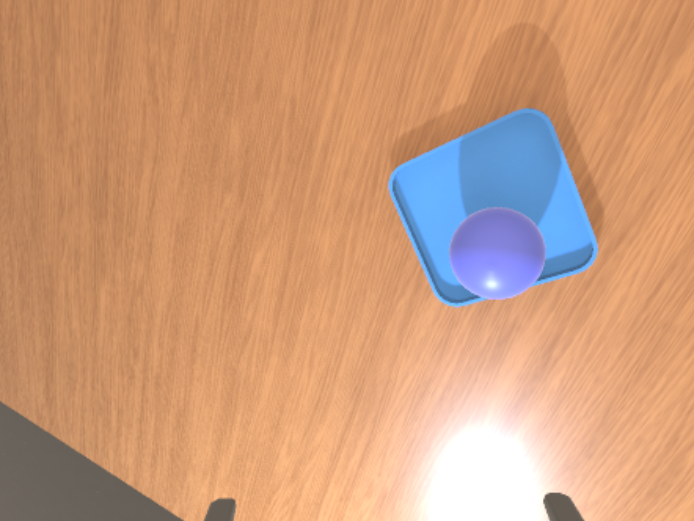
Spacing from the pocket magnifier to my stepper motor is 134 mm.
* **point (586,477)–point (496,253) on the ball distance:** 211 mm
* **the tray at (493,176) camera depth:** 291 mm
